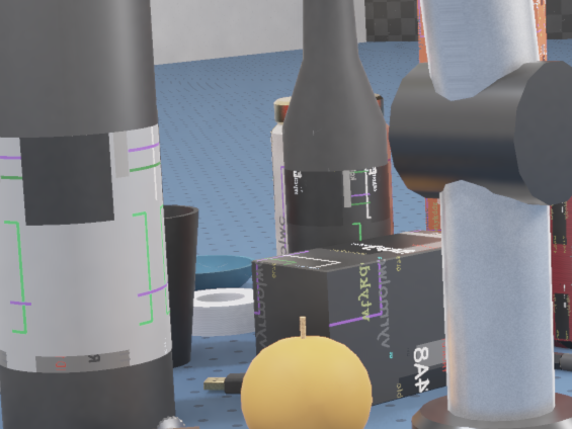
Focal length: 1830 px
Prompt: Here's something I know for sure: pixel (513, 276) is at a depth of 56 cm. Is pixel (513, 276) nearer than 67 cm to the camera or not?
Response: Yes.

